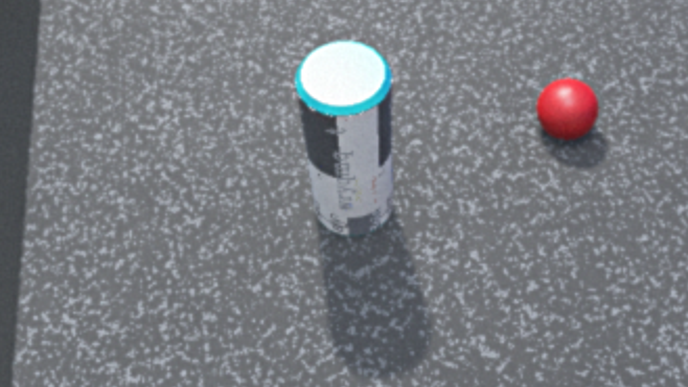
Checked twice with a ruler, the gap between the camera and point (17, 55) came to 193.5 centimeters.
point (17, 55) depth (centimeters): 193.5
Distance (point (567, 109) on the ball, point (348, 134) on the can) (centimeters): 17.9
